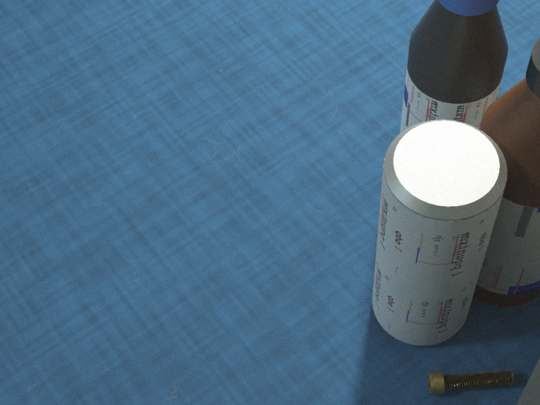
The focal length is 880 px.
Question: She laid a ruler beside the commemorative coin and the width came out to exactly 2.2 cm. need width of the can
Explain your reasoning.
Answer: Depth ≈ 39.8 cm
Opposite edges: (379, 216), (487, 248)
Size in the image = √((487 − 379)² + (248 − 216)²) = 113 px
Physical size = depth × size in the image / focal length = 39.8 × 113 / 880 = 5.1 cm
